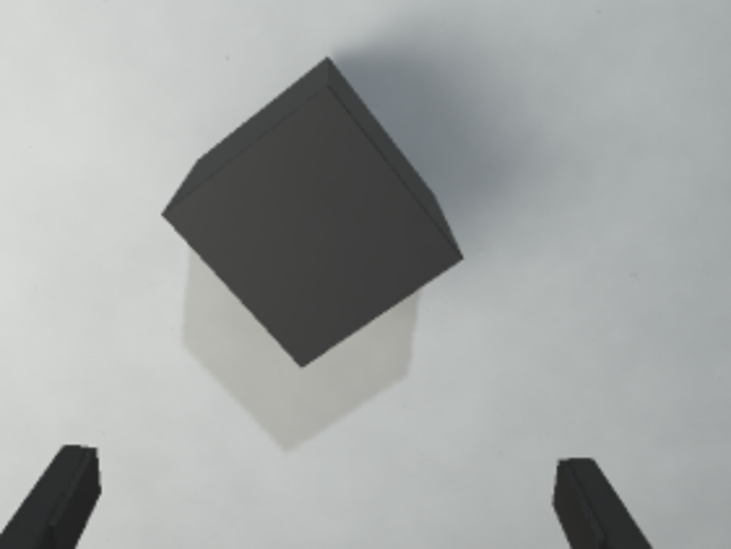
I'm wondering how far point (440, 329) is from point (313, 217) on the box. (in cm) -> 14.2 cm
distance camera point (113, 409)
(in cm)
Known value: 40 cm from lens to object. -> 40 cm
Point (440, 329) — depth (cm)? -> 38.8 cm
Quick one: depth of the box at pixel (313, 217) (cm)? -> 27 cm
